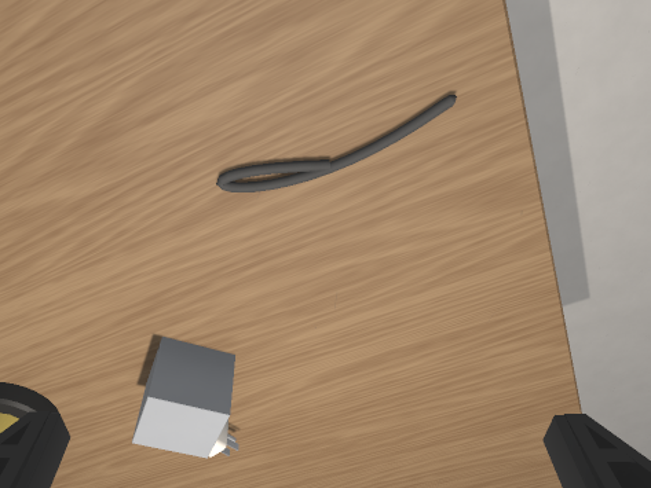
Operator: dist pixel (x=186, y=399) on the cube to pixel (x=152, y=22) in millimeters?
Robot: Measured point to point, pixel (x=186, y=399) on the cube and pixel (x=152, y=22) are 250 mm apart.
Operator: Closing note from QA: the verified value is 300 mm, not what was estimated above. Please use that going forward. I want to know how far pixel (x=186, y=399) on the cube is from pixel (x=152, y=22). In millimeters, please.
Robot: The segment joining pixel (x=186, y=399) on the cube and pixel (x=152, y=22) has a length of 300 mm.
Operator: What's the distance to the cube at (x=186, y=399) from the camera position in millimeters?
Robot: The z-distance from the camera to the cube at (x=186, y=399) is 452 mm.
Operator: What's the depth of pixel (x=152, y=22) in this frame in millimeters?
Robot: The distance between the lens and pixel (x=152, y=22) is 339 mm.
